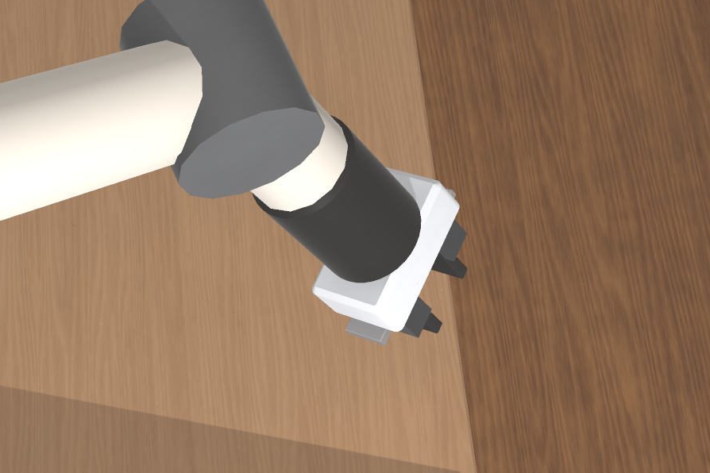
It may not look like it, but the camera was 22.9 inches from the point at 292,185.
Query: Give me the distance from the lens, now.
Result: 22.9 inches
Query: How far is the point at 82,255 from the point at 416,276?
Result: Approx. 15.6 inches
